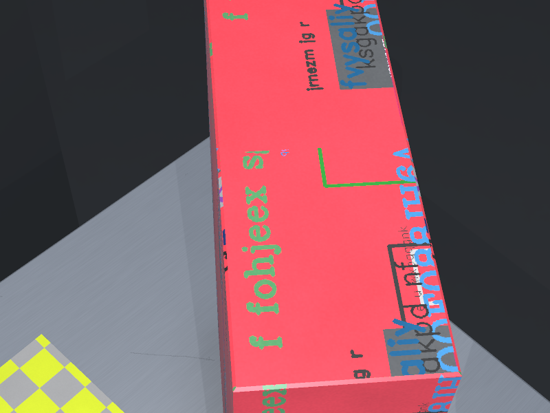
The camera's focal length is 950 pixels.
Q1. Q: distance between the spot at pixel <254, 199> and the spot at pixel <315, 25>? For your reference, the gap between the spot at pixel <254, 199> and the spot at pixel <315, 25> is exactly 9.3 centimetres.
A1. 9.3 centimetres

